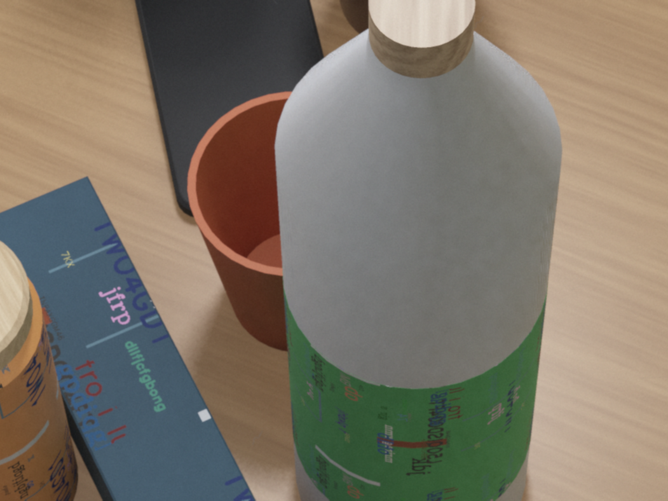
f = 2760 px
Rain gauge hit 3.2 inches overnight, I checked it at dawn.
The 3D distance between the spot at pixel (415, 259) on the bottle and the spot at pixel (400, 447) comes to 5 inches.
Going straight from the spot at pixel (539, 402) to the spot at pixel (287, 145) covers 10.1 inches.
